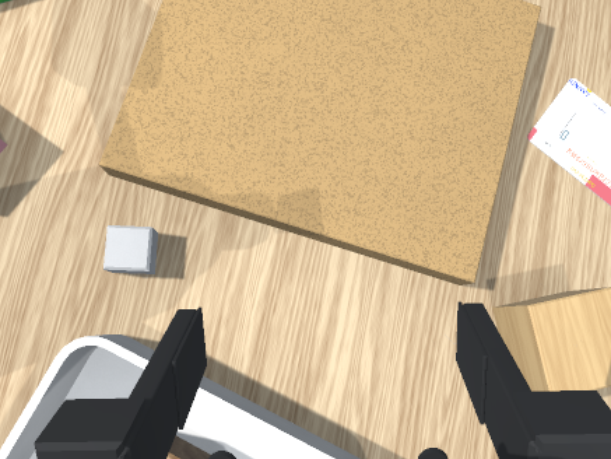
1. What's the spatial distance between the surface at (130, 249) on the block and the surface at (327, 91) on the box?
13.7 cm
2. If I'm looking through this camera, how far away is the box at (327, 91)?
34.2 cm
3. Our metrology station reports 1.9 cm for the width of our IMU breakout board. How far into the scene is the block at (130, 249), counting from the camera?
32.2 cm
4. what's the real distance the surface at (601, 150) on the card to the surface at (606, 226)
4.8 cm
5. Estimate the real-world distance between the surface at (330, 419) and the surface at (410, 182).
13.8 cm
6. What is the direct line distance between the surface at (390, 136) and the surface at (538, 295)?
13.1 cm
